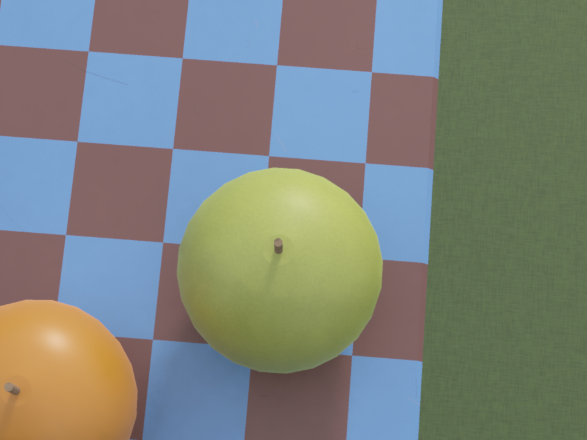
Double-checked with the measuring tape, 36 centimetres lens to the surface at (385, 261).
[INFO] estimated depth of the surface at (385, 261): 36 centimetres
